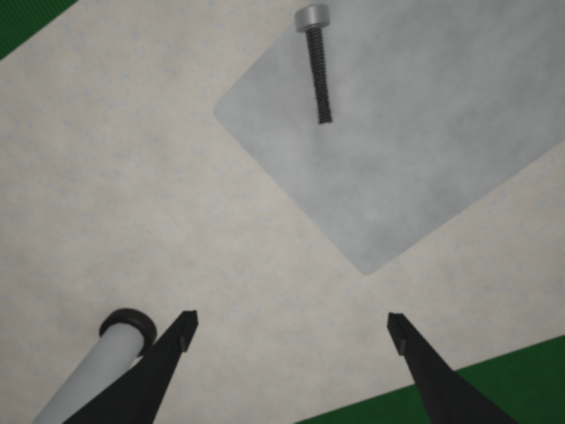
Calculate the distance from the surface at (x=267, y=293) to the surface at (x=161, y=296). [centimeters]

17.5 cm

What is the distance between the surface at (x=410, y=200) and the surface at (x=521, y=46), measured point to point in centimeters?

21.2 cm

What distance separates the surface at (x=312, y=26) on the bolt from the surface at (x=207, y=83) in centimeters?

14.2 cm

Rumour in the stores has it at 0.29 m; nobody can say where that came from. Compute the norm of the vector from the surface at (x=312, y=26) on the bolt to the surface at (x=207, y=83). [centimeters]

14.2 cm

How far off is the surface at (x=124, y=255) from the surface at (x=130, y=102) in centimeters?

23 cm

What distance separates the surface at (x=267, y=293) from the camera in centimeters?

48.2 cm

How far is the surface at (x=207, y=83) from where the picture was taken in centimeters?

37.6 cm

